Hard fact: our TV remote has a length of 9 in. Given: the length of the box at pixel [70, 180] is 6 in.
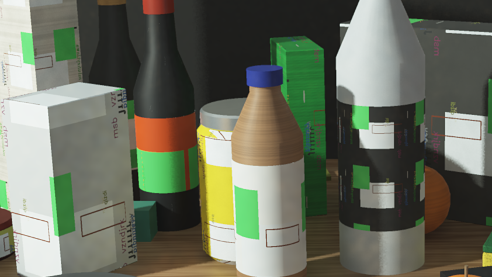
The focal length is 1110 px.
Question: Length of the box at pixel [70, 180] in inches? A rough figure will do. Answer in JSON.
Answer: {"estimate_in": 6}

